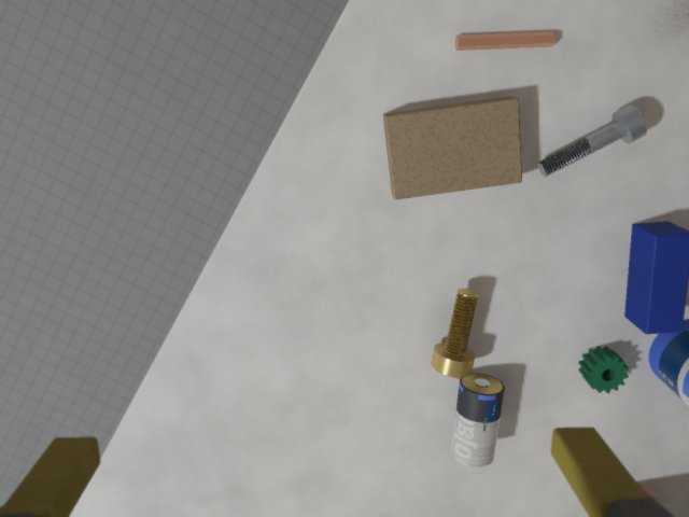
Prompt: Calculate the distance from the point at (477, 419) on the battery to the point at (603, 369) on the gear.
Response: Roughly 4 in

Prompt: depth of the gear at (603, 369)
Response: Roughly 17.4 in

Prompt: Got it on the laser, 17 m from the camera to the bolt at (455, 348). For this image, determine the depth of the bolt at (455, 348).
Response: 17 m can't be right. It looks like about 16.9 in.

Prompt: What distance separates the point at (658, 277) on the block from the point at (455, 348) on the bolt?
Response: Roughly 5.7 in

